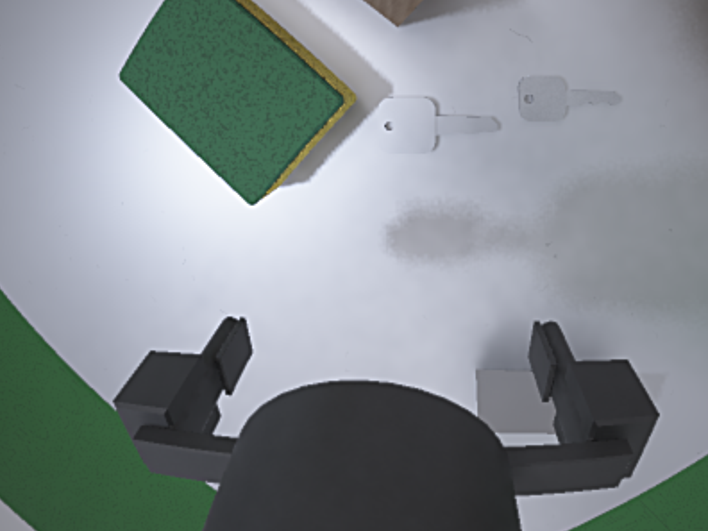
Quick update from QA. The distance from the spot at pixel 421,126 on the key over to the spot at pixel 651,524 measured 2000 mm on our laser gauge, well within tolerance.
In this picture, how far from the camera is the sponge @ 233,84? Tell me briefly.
The depth of the sponge @ 233,84 is 164 mm.
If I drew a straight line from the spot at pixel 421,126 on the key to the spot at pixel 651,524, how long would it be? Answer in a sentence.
A straight line from the spot at pixel 421,126 on the key to the spot at pixel 651,524 would be 2000 mm long.
